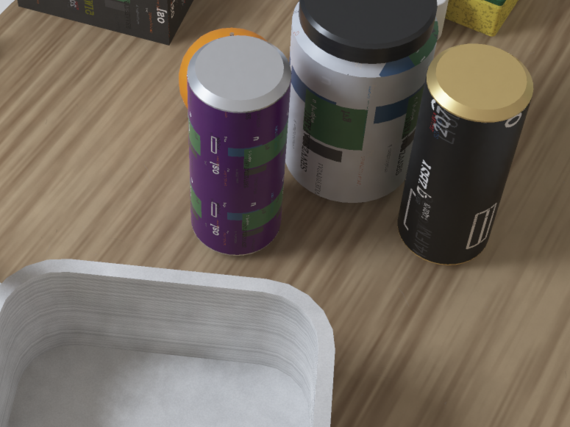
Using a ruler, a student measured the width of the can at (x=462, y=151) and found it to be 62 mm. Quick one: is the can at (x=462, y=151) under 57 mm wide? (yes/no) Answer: No.
